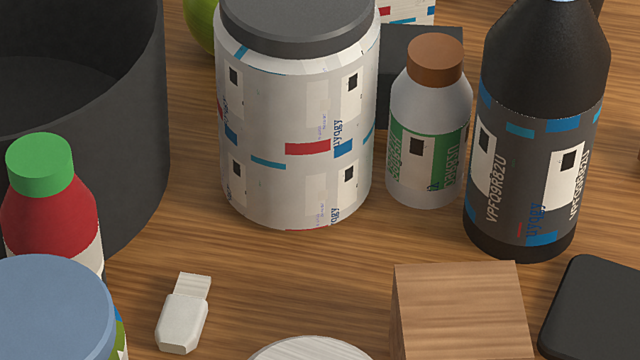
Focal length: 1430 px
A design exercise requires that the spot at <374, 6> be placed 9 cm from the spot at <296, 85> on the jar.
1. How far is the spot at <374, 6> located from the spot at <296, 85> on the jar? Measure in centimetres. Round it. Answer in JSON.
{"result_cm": 6}
